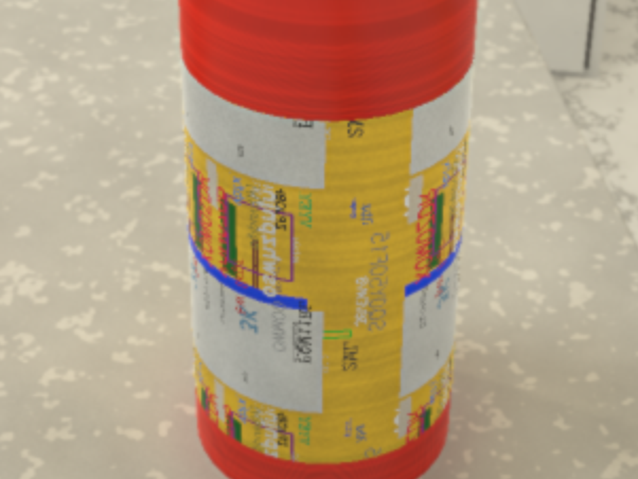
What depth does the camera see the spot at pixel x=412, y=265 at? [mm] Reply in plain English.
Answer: The spot at pixel x=412, y=265 sits about 372 mm away.
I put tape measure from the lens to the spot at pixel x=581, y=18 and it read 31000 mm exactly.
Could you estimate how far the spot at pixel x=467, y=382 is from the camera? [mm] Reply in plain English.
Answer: About 446 mm.
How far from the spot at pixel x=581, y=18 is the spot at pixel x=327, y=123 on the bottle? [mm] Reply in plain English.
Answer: Approximately 1603 mm.
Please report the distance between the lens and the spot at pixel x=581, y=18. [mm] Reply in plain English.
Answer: About 1900 mm, going by the photo. Is 31000 mm a typo?
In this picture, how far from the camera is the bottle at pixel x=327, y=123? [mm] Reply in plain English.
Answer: Roughly 343 mm from the viewpoint.
